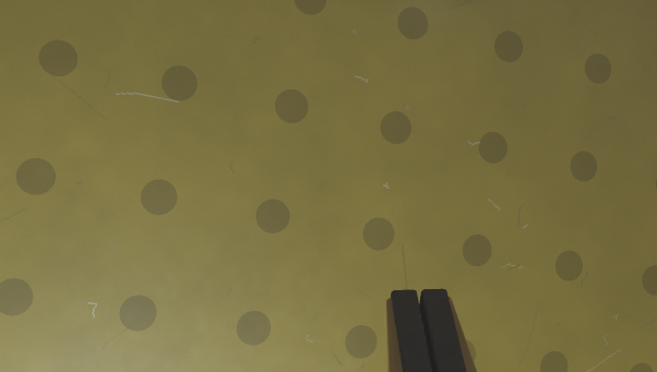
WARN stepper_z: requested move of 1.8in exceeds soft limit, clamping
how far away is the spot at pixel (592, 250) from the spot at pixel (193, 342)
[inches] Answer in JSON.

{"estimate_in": 8.7}

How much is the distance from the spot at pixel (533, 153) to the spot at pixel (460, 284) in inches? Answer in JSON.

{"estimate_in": 3.2}

